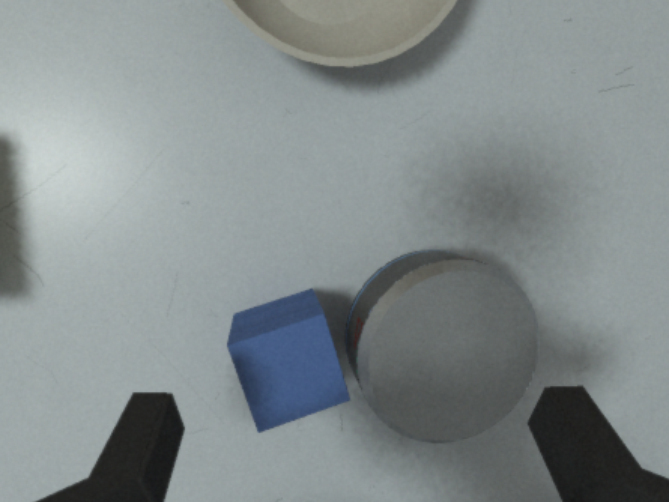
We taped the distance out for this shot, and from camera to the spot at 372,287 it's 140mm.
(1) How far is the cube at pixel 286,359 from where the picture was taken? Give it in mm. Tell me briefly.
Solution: 121mm from the camera.
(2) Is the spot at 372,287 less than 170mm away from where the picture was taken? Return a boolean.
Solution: True
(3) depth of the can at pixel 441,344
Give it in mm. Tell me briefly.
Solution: 132mm.
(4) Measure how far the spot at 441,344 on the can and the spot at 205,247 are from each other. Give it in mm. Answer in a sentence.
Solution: It comes to 86mm.
